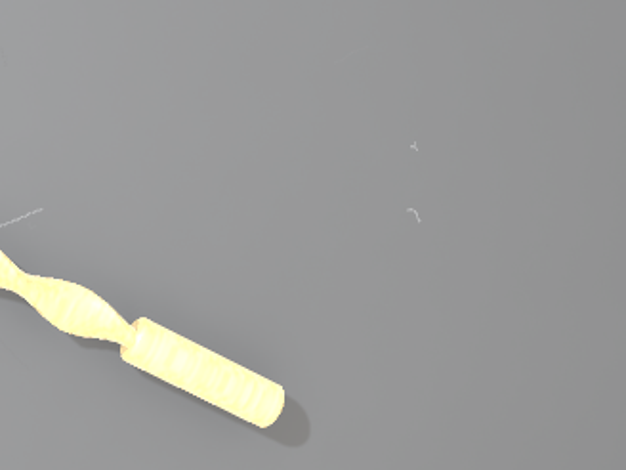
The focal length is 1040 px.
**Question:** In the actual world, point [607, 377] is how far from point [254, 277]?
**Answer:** approx. 9.1 centimeters

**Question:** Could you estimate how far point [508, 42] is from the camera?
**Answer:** approx. 24.4 centimeters

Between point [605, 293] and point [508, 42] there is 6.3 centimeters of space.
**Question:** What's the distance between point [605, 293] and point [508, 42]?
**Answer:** 6.3 centimeters

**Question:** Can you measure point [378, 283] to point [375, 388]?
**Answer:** approx. 2.3 centimeters

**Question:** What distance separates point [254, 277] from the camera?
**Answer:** approx. 22 centimeters

